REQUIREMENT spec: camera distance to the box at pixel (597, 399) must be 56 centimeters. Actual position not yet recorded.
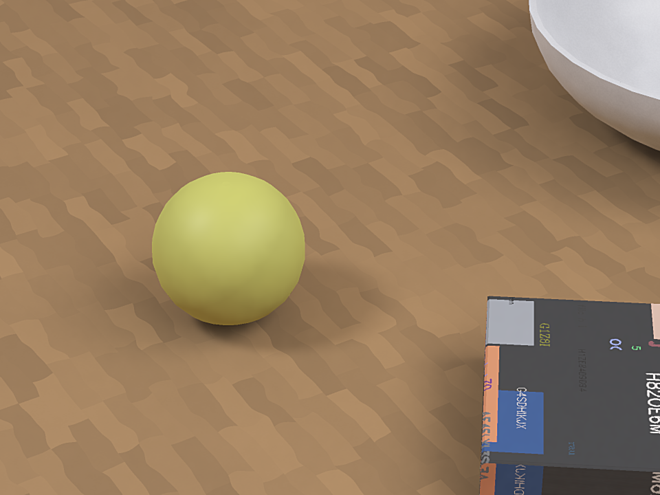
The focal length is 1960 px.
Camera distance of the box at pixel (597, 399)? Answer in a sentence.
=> The z-distance from the camera to the box at pixel (597, 399) is 65.2 centimeters.
